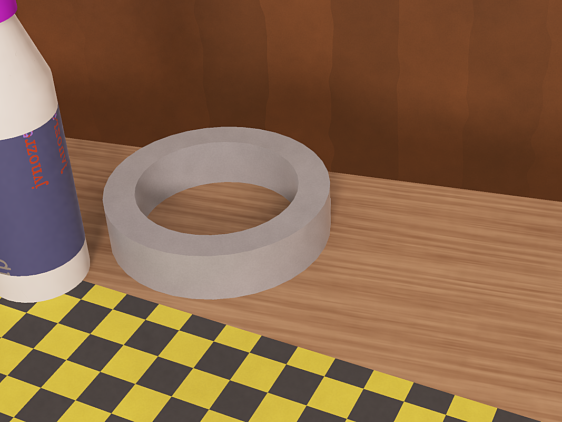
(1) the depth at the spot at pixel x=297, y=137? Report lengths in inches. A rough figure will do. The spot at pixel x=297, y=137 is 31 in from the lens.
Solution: 31 in
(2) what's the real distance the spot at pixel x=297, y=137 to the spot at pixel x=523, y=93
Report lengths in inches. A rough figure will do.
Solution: 7 in
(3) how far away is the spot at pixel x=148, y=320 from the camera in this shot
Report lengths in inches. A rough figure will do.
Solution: 16 in
